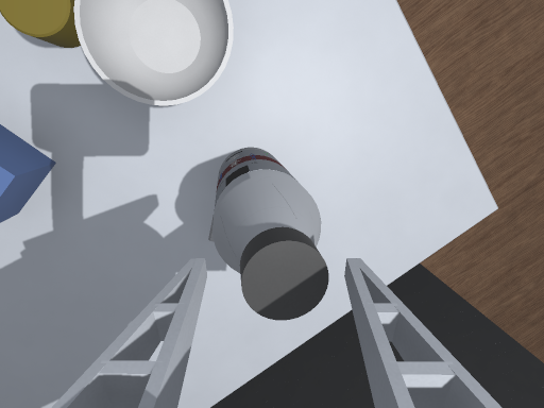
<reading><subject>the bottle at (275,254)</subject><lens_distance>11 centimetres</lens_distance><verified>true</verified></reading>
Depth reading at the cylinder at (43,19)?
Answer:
19 centimetres
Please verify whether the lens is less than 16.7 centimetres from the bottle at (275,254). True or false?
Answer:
true
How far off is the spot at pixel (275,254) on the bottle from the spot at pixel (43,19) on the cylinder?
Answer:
19.6 centimetres
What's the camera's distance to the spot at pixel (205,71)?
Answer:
23.1 centimetres
